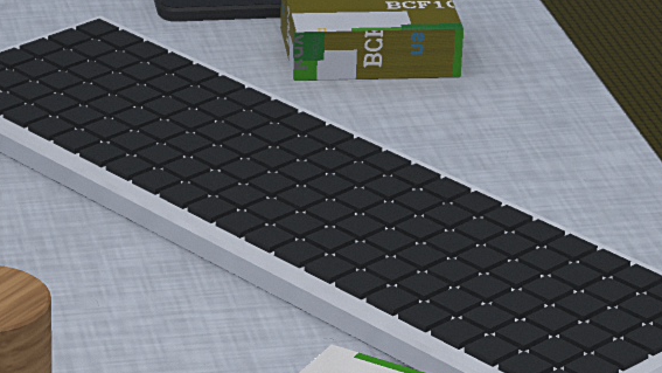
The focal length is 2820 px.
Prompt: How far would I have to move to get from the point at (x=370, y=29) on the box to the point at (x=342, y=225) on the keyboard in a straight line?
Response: 0.6 feet

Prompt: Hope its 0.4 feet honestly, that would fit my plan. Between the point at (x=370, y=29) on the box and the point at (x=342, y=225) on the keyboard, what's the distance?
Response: 0.6 feet

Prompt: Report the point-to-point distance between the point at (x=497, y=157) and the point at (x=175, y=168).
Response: 0.5 feet

